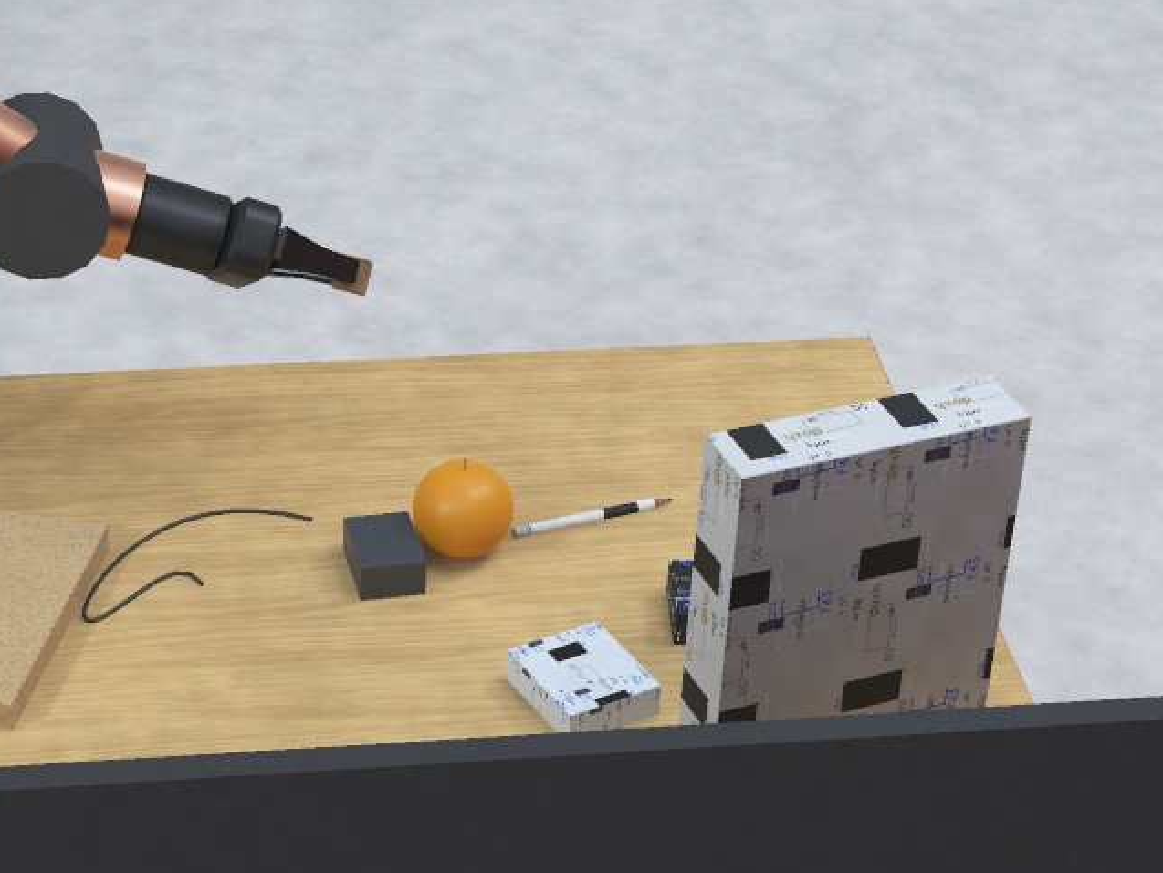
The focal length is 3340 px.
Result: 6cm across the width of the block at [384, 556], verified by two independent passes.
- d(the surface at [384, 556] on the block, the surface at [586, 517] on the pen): 19cm.
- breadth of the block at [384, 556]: 6cm.
